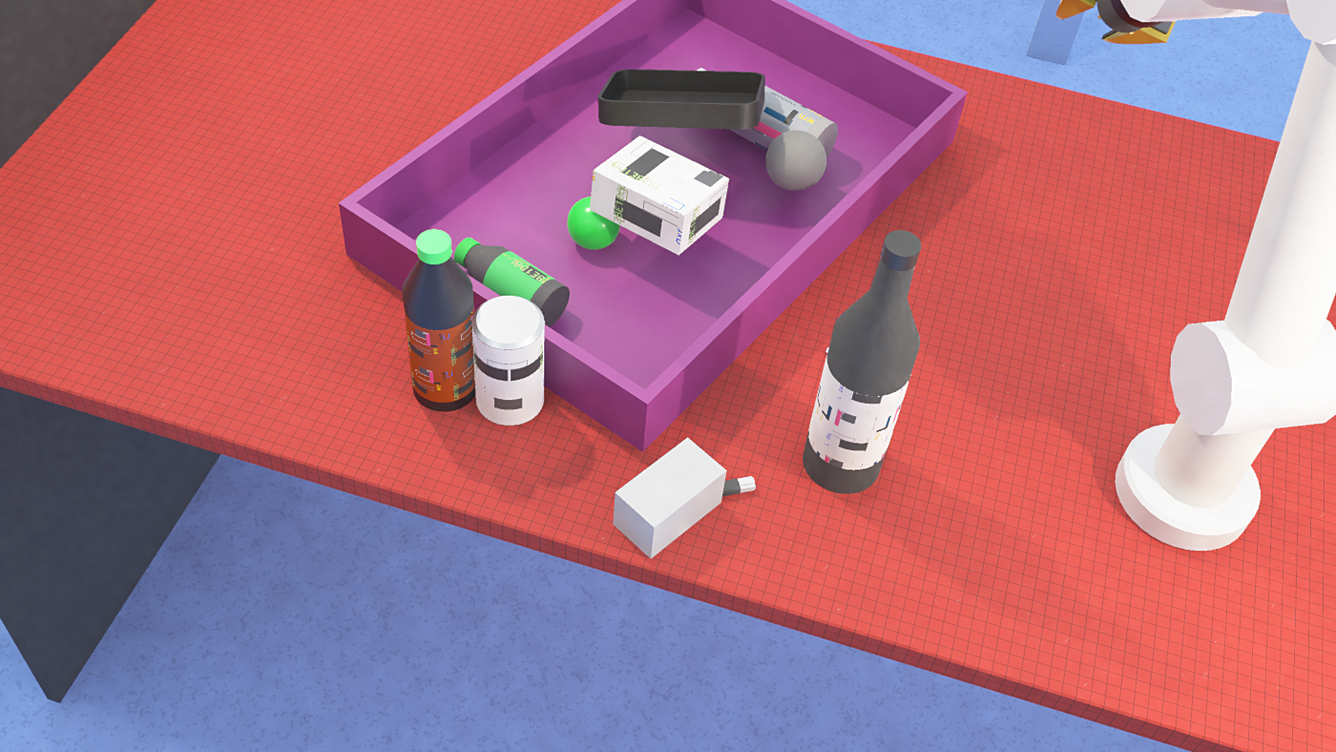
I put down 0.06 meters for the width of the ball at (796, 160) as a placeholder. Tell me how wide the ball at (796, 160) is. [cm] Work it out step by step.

Distance from the camera ~ 153.7 cm
Edge pixels: (765, 160), (825, 160)
Apparent size = 825 - 765 = 60 px
Focal length ~ 1420 px
Physical size = distance from the camera * apparent size / focal length = 153.7 * 60 / 1420 = 6.5 cm
